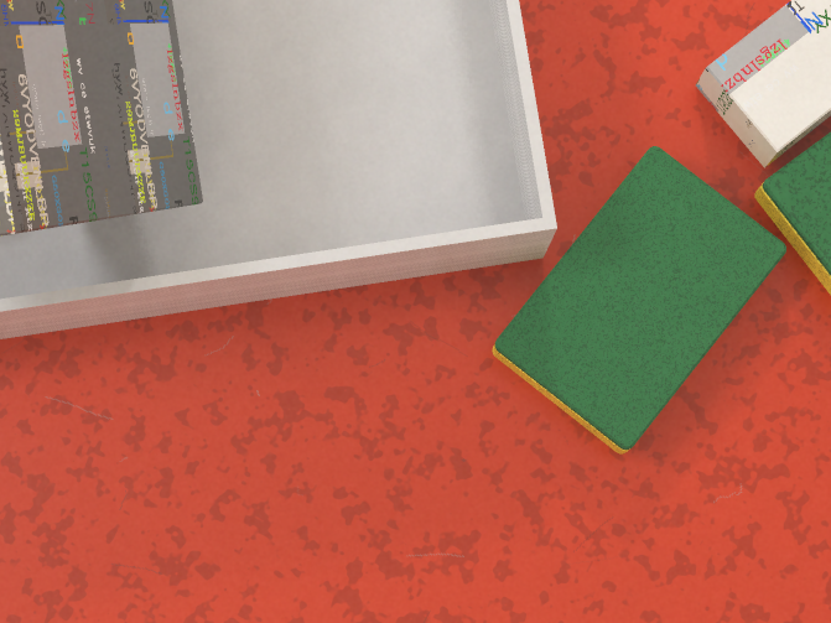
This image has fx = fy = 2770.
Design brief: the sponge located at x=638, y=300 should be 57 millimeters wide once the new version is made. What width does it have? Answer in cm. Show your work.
Distance ≈ 113.9 cm
Edges: (571, 246), (706, 352)
Span in pixels = √((706 - 571)² + (352 - 246)²) = 172 px
Physical span = distance × span in pixels / focal length = 113.9 × 172 / 2770 = 7.1 cm
